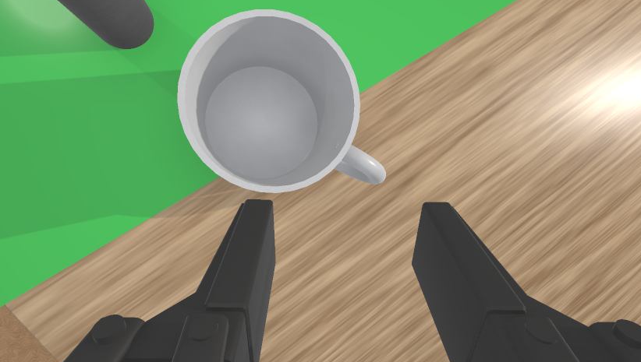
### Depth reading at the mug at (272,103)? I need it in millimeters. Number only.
226

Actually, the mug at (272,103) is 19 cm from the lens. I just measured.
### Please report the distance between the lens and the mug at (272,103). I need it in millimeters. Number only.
190

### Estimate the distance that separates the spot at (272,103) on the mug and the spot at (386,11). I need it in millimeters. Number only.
95

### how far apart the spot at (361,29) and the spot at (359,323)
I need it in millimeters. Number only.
189

